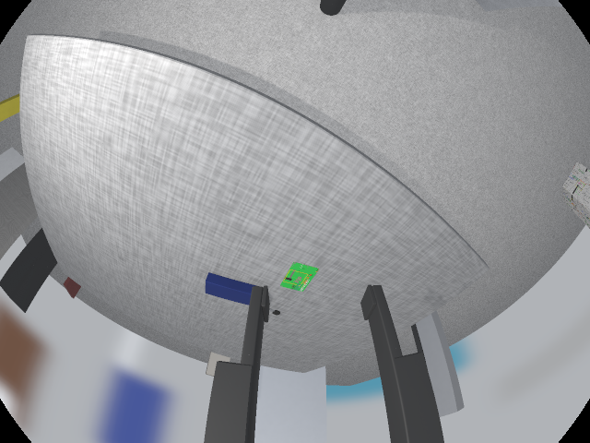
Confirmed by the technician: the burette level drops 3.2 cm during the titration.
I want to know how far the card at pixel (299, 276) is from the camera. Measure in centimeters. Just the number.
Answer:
42.4
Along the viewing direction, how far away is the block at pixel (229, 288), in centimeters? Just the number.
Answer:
42
